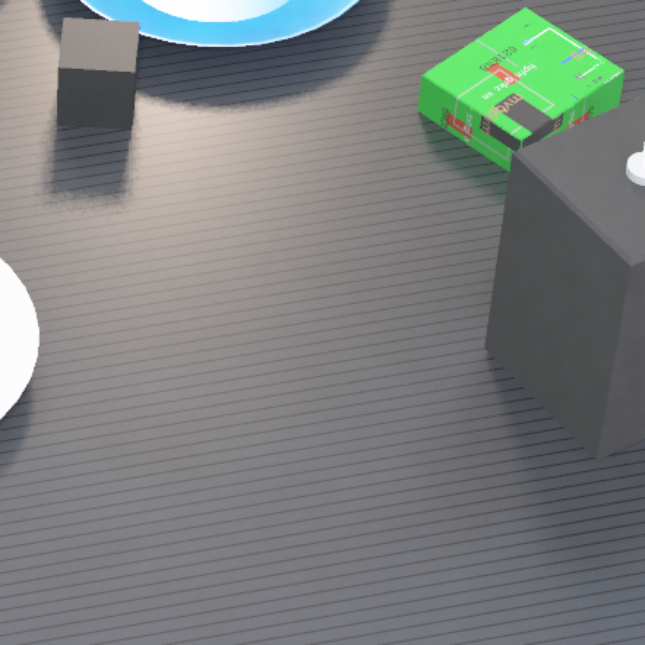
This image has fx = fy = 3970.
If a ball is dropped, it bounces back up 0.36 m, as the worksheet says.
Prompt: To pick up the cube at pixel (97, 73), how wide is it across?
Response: ~0.04 m

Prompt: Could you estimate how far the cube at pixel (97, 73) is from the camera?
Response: ~2.2 m

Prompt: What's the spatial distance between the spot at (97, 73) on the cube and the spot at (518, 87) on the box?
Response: ~0.23 m

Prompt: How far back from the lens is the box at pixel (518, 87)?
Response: ~2.21 m

